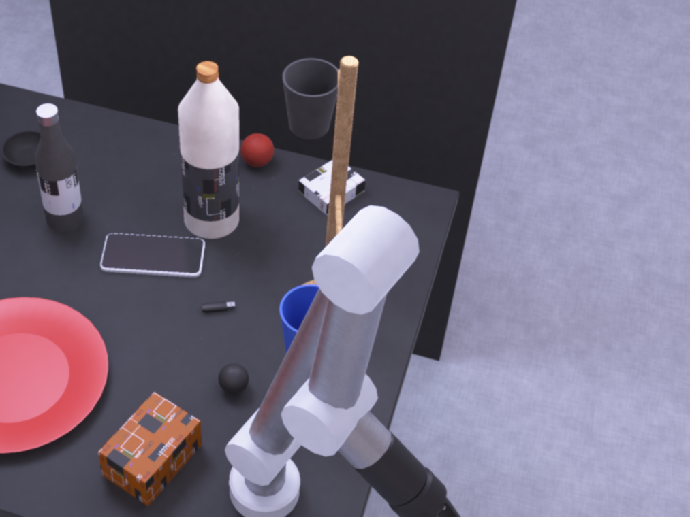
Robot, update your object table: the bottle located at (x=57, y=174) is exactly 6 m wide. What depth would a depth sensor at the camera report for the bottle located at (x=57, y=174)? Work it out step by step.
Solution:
6 m can't be right, so I'll go by the picture.
True span ≈ 5.9 cm
Edges: (37, 170), (76, 164)
Span in the image = sqrt((76 - 37)^2 + (170 - 164)^2) = 39 px
Focal length ≈ 1170 px
Depth = focal length * true span / span in the image = 1170 * 5.9 / 39 = 177.0 cm
